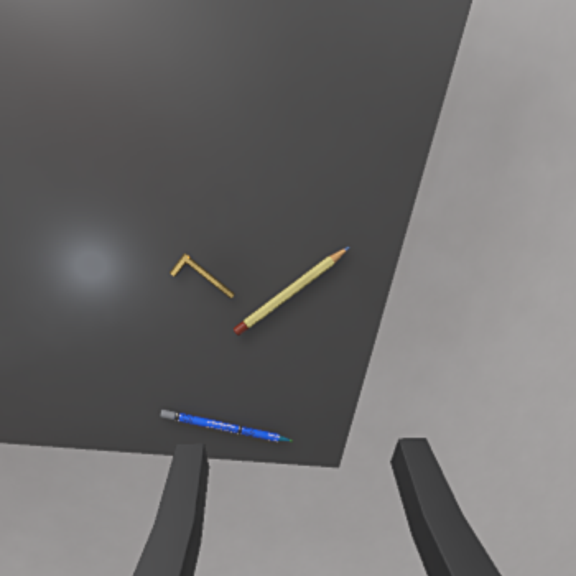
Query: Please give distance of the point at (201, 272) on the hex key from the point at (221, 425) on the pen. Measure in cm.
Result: Roughly 16.2 cm.
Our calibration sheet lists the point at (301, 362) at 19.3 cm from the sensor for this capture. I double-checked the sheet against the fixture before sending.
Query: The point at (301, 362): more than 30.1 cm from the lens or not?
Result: No.
